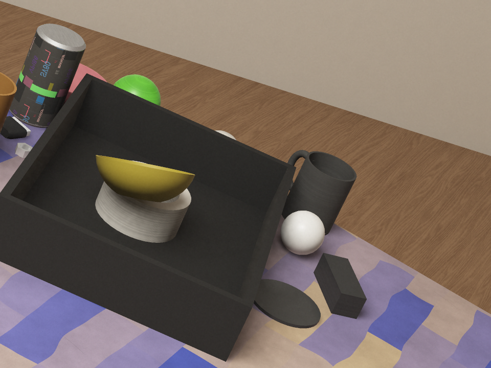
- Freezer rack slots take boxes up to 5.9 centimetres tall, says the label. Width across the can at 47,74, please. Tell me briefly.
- Around 6 centimetres, I'd say.
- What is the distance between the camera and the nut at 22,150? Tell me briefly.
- Looks like 200 centimetres.
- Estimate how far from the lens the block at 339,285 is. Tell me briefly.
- The camera is 198 centimetres from the block at 339,285.
